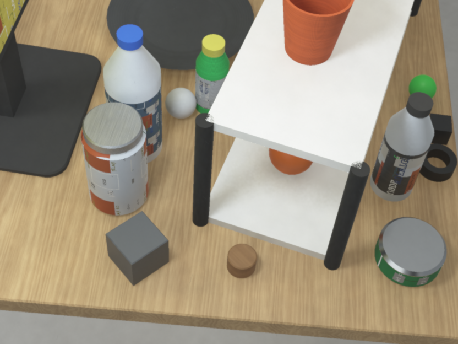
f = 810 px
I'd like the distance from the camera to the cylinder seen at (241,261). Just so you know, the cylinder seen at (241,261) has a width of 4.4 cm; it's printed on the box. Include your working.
Actual size = 4.4 cm (given)
Endpoints: (227, 261), (256, 261)
Apparent size = 256 − 227 = 29 px
Depth = focal length × actual size / apparent size = 810 × 4.4 / 29 = 122.9 cm
